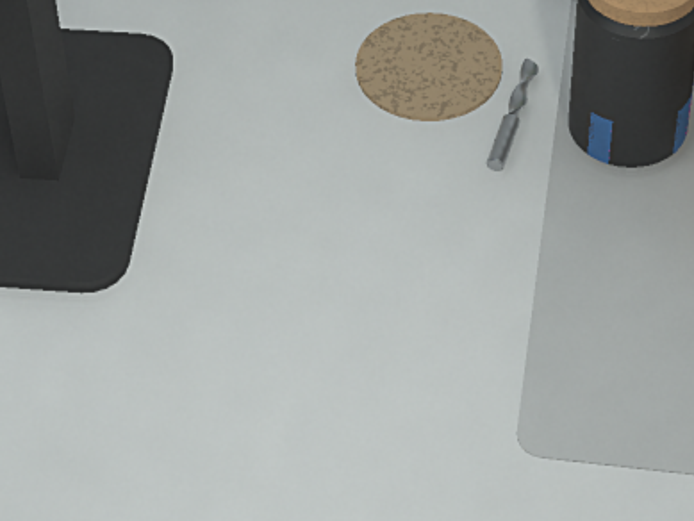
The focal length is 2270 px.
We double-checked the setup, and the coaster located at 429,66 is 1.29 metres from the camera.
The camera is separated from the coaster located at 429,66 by 1.29 metres.
